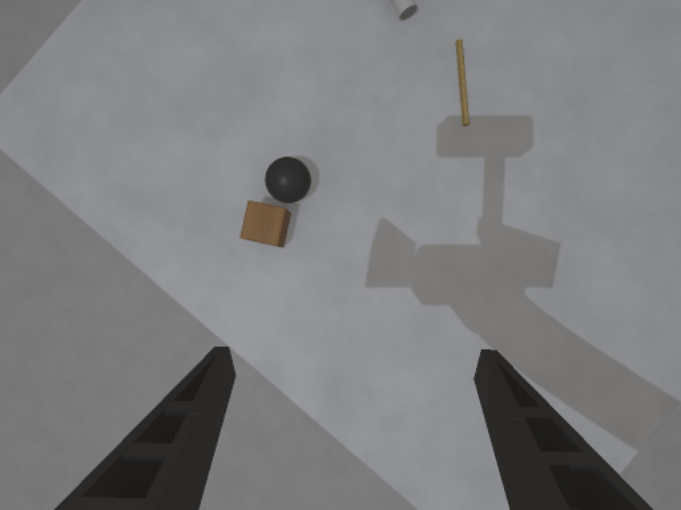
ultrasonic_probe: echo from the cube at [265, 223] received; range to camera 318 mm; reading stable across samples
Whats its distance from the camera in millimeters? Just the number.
318
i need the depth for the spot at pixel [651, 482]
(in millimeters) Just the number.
961
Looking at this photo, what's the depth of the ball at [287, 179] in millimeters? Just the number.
312
